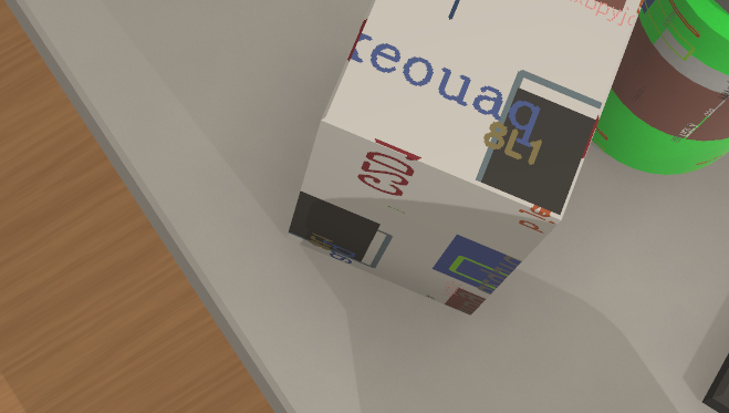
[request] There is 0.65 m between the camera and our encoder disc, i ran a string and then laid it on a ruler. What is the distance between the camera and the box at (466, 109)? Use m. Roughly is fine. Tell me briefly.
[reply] 0.39 m.
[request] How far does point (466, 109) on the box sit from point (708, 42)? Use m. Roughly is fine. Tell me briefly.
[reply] Around 0.07 m.
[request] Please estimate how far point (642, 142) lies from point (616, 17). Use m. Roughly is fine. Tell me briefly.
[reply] They're about 0.1 m apart.
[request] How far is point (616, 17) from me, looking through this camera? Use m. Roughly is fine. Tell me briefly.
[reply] About 0.4 m from the camera.
